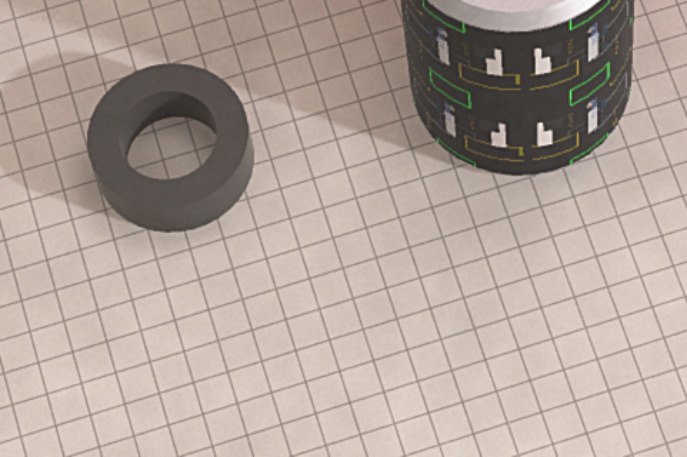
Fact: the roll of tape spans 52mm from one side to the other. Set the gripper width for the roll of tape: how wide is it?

Based on your figure, 52mm.

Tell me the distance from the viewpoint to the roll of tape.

The camera is 942mm from the roll of tape.

